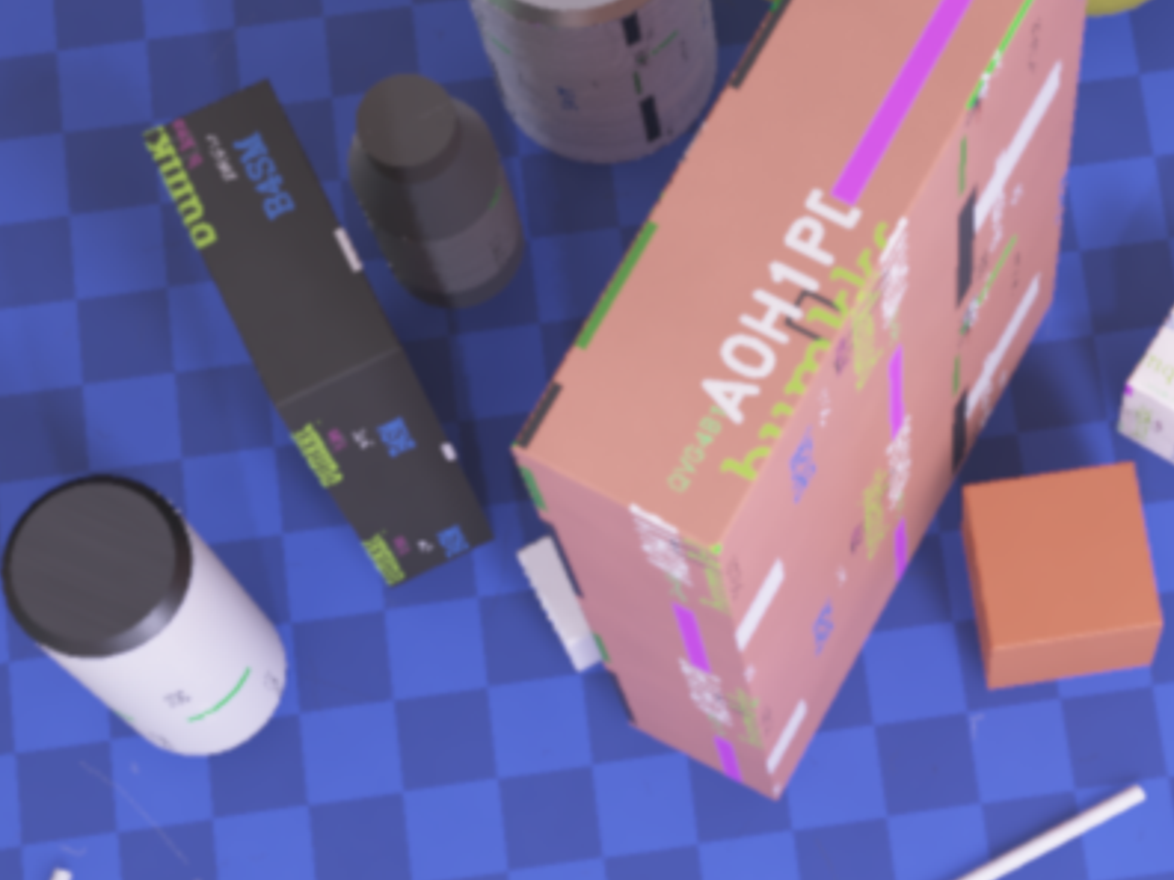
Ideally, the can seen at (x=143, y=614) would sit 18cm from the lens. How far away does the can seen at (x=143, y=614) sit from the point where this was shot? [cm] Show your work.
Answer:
Actual span: about 5.0 cm
Edge pixels: (81, 680), (209, 552)
Apparent span = sqrt((209 - 81)^2 + (680 - 552)^2) = 181 px
Focal length: about 3030 px
Distance = focal length * actual span / apparent span = 3030 * 5.0 / 181 = 83.7 cm
